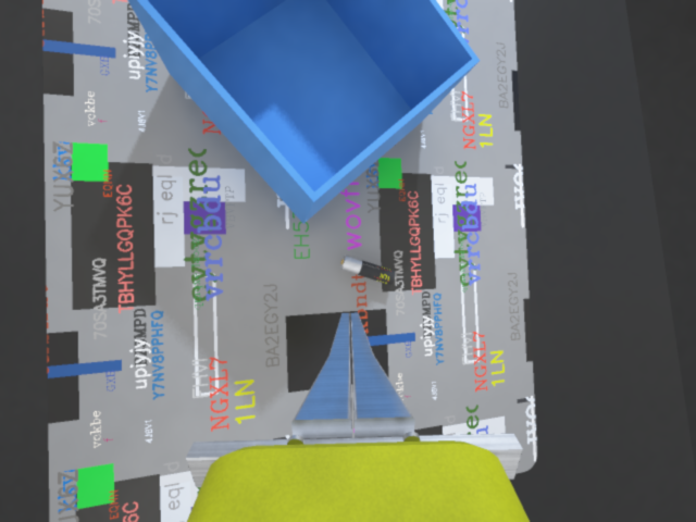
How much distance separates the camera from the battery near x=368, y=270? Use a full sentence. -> The distance from the camera to the battery near x=368, y=270 is 26.7 cm.
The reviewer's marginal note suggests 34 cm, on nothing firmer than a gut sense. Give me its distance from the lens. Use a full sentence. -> The distance from the camera to the battery near x=368, y=270 is 26.7 cm.
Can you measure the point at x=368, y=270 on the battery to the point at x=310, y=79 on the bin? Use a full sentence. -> The distance from the point at x=368, y=270 on the battery to the point at x=310, y=79 on the bin is 18.4 cm.
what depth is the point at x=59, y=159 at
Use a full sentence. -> In camera coordinates, the point at x=59, y=159 has a depth of 22.9 cm.
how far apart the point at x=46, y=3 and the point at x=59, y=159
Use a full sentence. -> Measured point to point, the point at x=46, y=3 and the point at x=59, y=159 are 12.3 cm apart.
